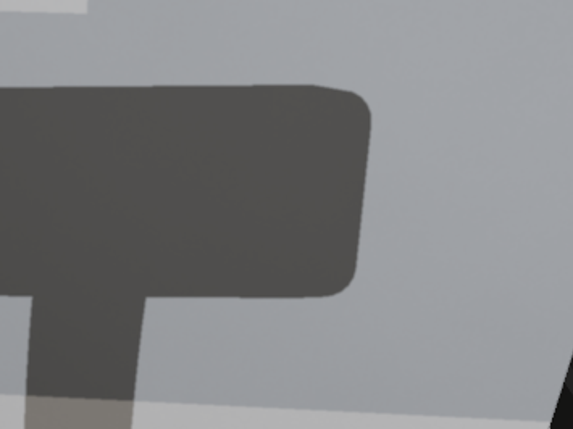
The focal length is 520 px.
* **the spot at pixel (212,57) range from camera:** 68 mm
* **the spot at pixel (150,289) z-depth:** 78 mm
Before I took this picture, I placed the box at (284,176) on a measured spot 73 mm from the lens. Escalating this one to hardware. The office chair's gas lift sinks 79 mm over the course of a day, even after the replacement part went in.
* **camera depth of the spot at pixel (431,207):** 74 mm
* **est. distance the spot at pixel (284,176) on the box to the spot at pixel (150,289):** 26 mm
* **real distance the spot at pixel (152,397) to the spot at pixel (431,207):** 52 mm
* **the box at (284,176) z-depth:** 73 mm
